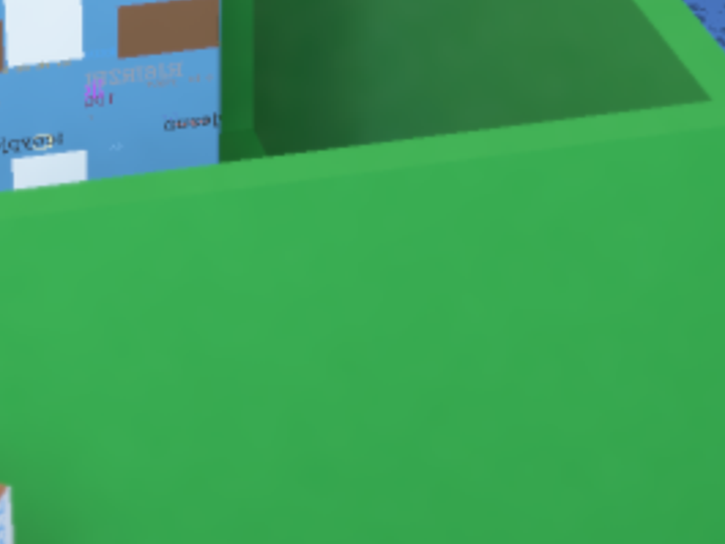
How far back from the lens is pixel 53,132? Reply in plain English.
It's 0.811 metres away.
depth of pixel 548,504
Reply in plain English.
I'd estimate 0.58 metres.
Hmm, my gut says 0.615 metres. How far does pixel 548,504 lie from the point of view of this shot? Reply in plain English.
Looks like 0.58 metres.
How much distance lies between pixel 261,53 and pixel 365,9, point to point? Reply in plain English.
0.147 metres or so.
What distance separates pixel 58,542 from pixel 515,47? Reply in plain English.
That's roughly 0.187 metres.
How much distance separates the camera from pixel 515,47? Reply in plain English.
I'd estimate 0.667 metres.
